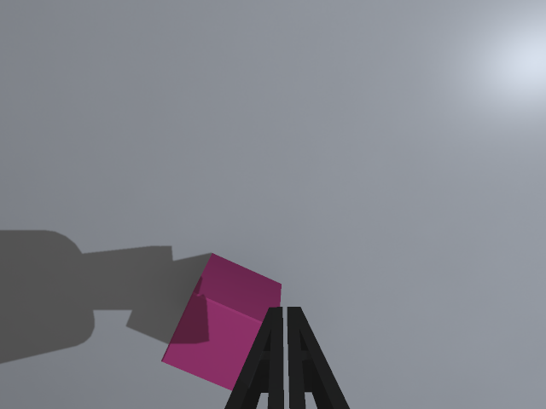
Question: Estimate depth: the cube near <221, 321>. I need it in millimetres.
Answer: 137

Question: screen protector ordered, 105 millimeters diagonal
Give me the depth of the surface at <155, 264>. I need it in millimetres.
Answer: 171

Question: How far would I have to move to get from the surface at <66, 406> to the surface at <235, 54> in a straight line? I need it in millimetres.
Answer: 201

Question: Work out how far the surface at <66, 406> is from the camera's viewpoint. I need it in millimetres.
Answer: 200

